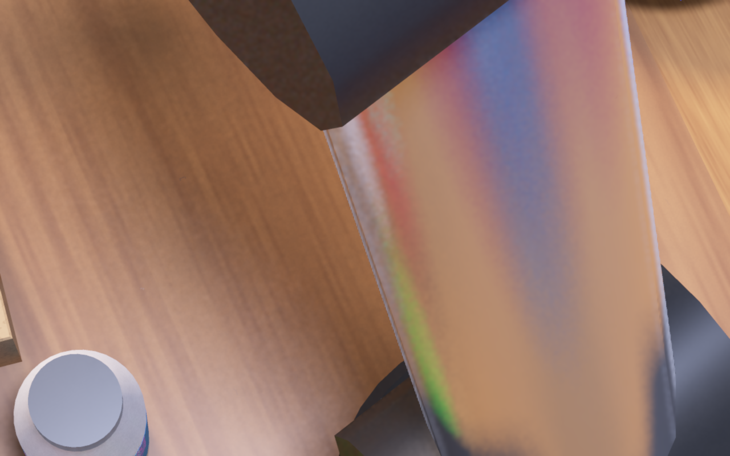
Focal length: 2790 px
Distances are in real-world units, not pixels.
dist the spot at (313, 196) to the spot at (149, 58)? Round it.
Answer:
8cm
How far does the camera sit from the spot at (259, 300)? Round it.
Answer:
102cm
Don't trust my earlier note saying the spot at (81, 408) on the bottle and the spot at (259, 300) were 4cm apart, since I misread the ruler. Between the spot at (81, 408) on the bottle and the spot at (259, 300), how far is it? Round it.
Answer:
15cm
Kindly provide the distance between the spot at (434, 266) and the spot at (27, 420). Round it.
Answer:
30cm
